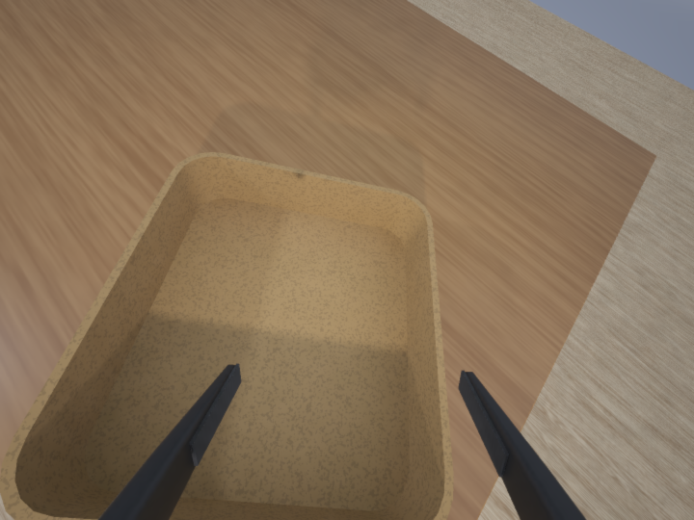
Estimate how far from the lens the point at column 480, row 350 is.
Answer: 264 millimetres
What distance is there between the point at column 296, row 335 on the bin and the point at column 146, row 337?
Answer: 112 millimetres
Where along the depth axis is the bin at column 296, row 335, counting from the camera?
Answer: 235 millimetres
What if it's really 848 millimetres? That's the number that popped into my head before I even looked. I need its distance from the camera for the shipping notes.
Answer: 235 millimetres
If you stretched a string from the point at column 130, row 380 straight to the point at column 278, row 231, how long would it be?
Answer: 164 millimetres
